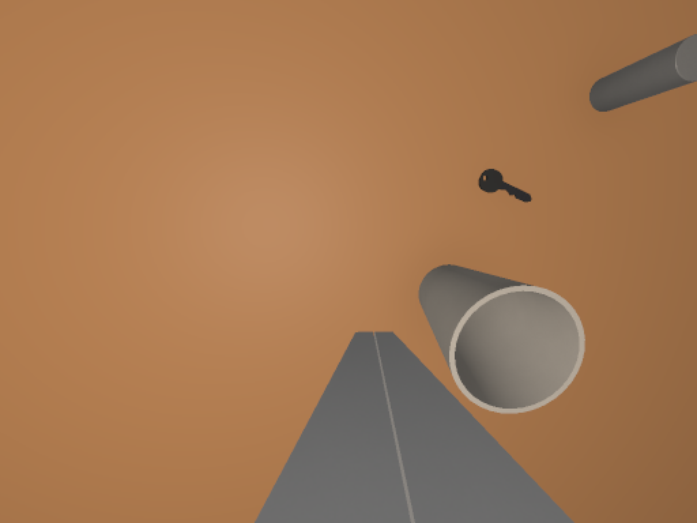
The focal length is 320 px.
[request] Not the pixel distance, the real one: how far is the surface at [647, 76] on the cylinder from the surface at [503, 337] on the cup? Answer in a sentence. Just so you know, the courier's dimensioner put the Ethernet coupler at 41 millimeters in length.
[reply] The distance is about 194 millimeters.
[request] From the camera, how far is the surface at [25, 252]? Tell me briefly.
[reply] Looks like 269 millimeters.
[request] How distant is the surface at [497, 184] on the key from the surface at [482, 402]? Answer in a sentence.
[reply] That's roughly 173 millimeters.
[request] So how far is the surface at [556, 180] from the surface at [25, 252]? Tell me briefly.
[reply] Straight line: 447 millimeters.
